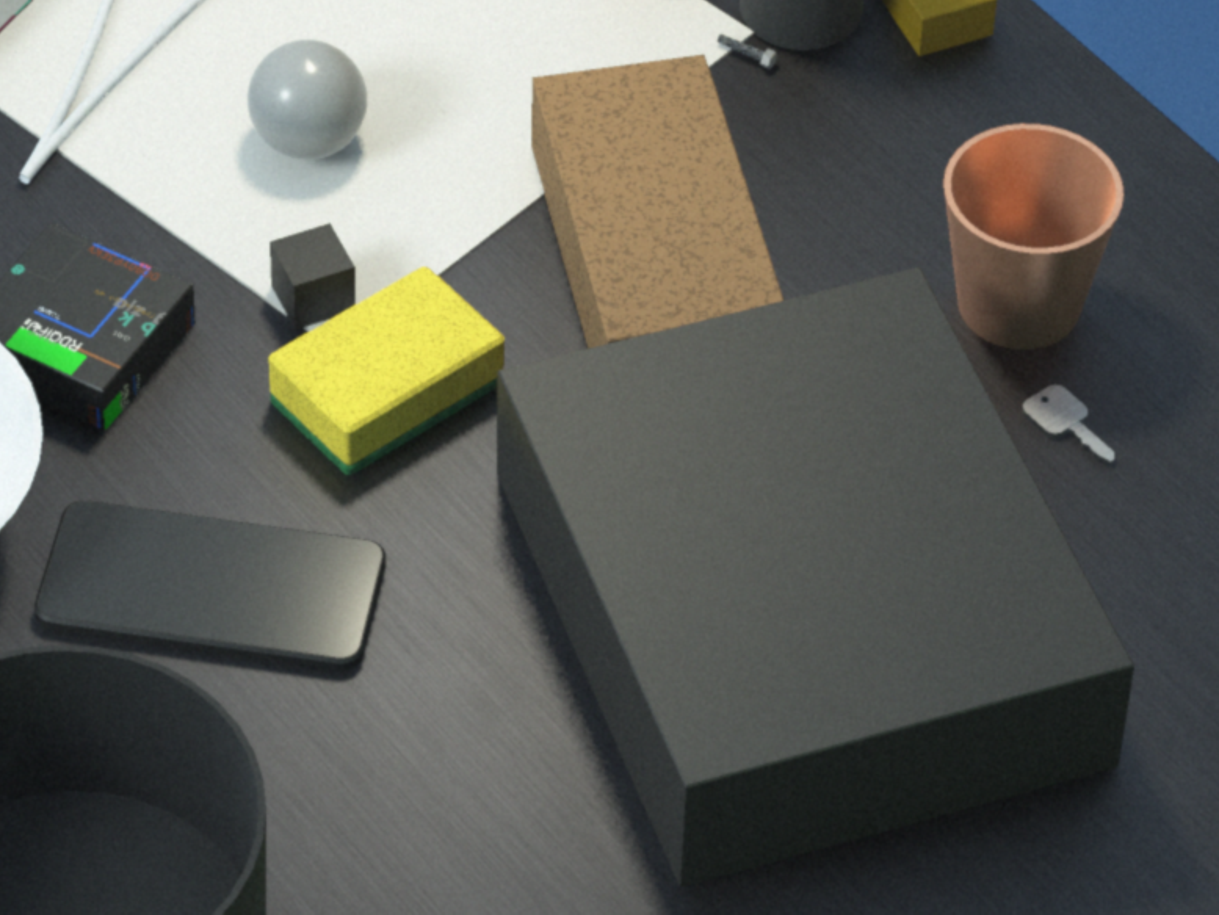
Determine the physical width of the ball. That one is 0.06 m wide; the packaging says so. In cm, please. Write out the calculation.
Real size ≈ 6.0 cm (from the question)
There's nothing to calculate: the width is 6.0 cm.
